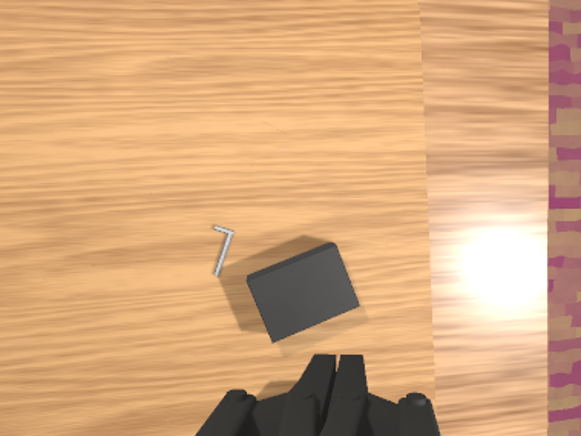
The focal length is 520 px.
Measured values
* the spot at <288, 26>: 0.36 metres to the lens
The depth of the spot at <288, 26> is 0.36 metres.
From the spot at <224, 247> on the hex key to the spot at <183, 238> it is 0.028 metres.
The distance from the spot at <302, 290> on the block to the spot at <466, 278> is 0.128 metres.
